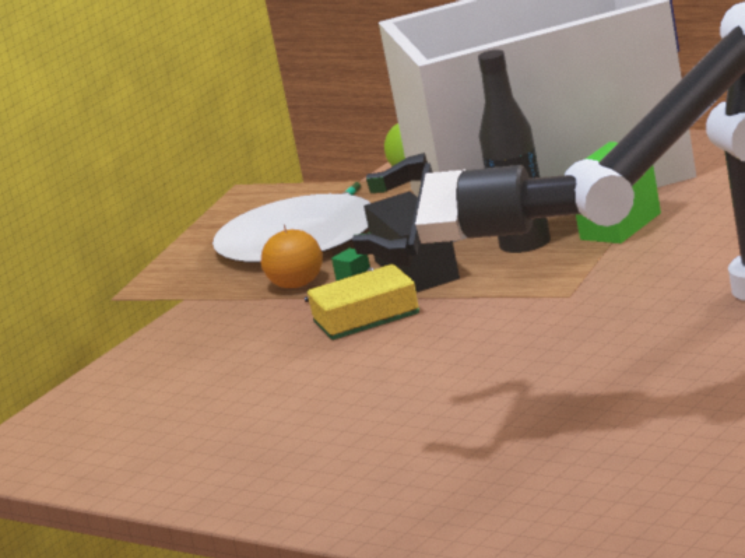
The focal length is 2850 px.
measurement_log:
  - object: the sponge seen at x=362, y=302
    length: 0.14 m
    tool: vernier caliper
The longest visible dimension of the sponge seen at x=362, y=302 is 0.14 m.
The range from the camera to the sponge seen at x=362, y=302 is 3.79 m.
